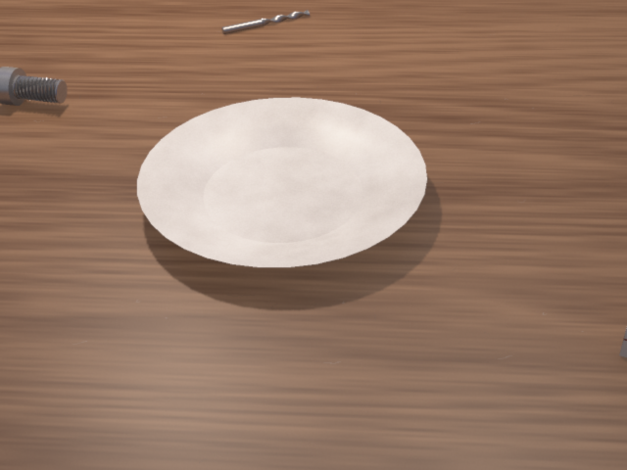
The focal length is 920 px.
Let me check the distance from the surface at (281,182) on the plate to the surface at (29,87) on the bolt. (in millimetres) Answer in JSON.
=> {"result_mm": 190}
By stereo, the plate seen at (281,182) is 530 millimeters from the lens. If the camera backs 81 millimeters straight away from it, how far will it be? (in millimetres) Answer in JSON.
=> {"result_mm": 611}
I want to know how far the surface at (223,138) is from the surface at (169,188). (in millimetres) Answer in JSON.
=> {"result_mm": 58}
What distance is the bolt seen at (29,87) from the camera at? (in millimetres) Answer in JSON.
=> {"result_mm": 596}
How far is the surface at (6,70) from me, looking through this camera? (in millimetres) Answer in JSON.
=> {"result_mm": 597}
